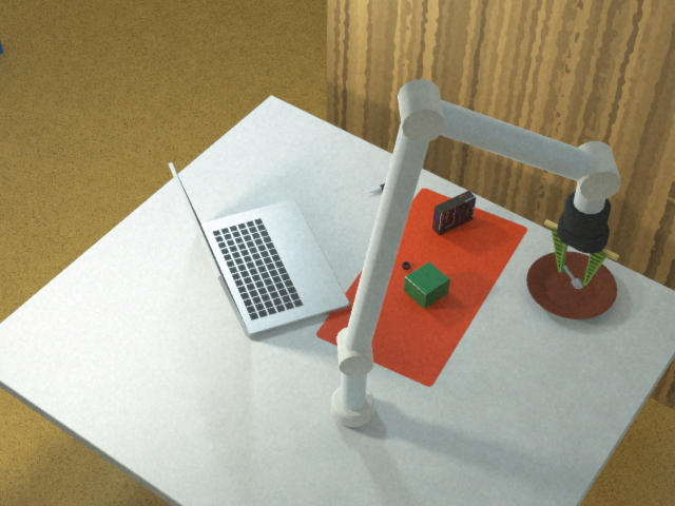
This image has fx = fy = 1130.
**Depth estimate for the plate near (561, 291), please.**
Approx. 2.33 meters

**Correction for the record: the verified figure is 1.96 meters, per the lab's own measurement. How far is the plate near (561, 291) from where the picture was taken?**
1.96 meters

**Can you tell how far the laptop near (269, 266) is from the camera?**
Approx. 1.98 meters

